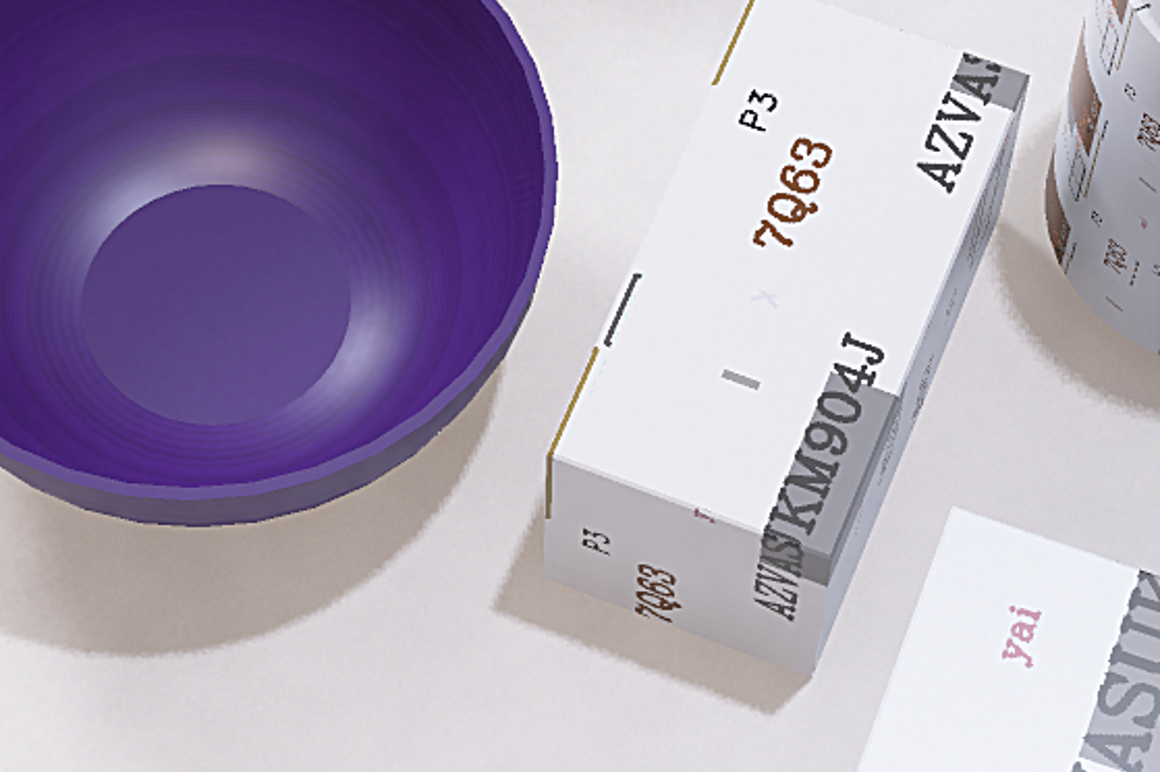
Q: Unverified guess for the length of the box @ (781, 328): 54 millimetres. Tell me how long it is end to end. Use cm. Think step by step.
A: Distance: about 99.1 cm
Endpoints: (657, 619), (896, 30)
Size in pixels = sqrt((896 - 657)^2 + (619 - 30)^2) = 636 px
Focal length: about 4310 px
Actual size = distance * size in pixels / focal length = 99.1 * 636 / 4310 = 14.6 cm
